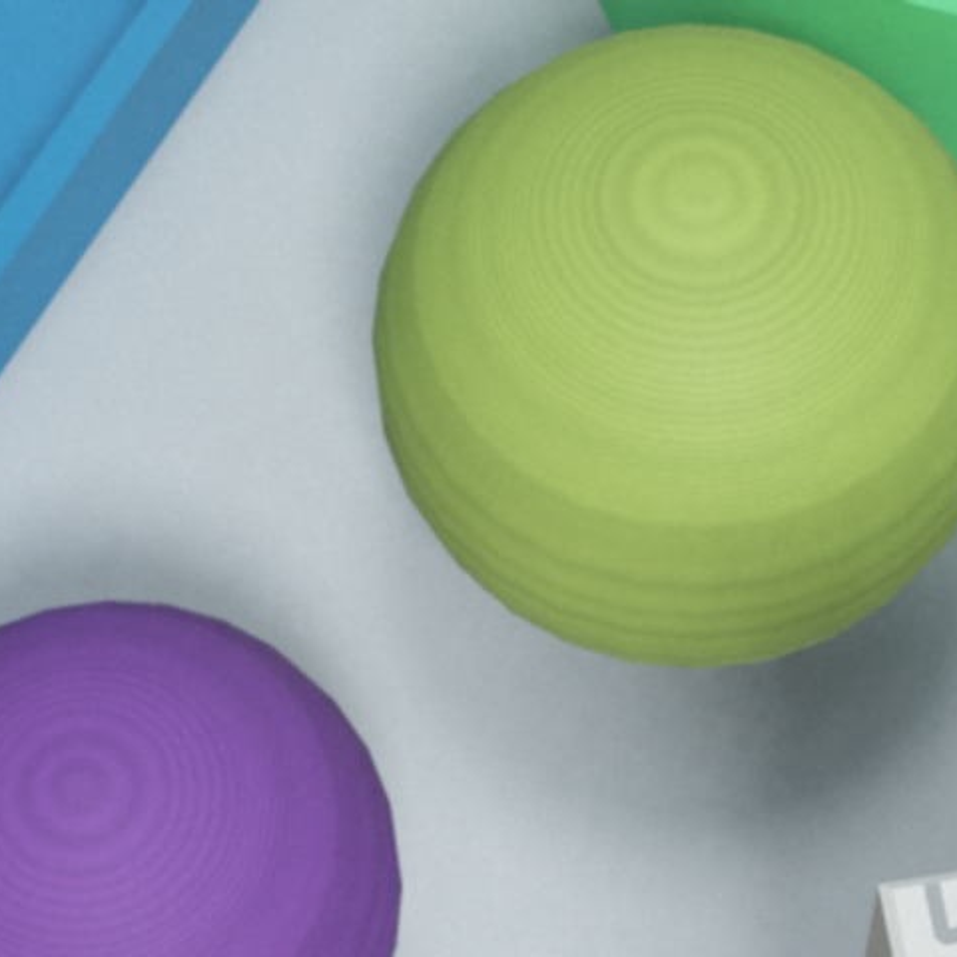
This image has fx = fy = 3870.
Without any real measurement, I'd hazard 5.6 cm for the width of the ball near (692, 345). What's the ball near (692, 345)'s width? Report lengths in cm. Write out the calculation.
Distance: about 39.3 cm
Edges: (466, 571), (918, 119)
Size in pixels = sqrt((918 - 466)^2 + (571 - 119)^2) = 639 px
Real size = distance * size in pixels / focal length = 39.3 * 639 / 3870 = 6.5 cm
